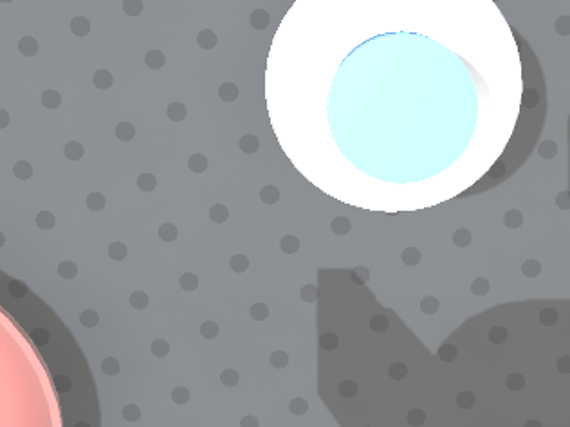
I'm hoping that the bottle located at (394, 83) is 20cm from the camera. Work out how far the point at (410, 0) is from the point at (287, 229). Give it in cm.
It comes to 16cm.
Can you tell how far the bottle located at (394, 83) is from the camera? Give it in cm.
Close to 18.1cm.
